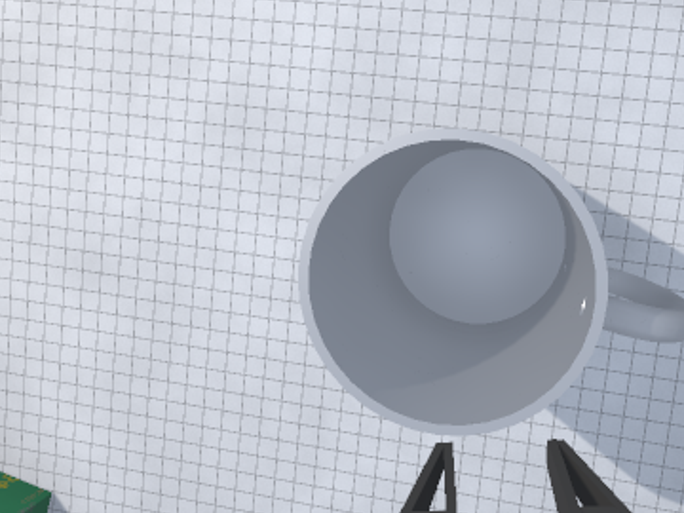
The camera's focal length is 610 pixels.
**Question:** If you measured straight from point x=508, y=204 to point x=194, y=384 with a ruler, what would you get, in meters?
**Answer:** 0.177

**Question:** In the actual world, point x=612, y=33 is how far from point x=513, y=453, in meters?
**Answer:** 0.191

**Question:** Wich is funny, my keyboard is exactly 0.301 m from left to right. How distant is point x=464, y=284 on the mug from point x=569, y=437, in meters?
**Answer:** 0.084

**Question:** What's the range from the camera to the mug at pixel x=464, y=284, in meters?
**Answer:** 0.266

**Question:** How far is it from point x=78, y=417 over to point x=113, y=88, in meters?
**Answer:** 0.167

